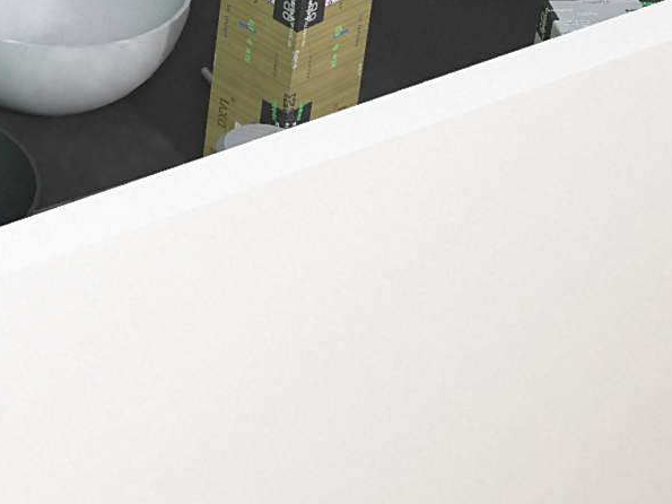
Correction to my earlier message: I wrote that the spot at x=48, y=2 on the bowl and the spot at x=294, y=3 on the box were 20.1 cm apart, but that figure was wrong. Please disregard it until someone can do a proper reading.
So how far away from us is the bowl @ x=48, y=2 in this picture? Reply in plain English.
The depth is 211.7 cm.
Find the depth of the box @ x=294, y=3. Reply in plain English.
Its depth is about 189.7 cm.
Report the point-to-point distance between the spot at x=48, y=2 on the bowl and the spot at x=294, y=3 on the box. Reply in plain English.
Roughly 27.5 cm.
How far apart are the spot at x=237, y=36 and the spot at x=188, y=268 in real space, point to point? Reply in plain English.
Roughly 98.3 cm in a straight line.
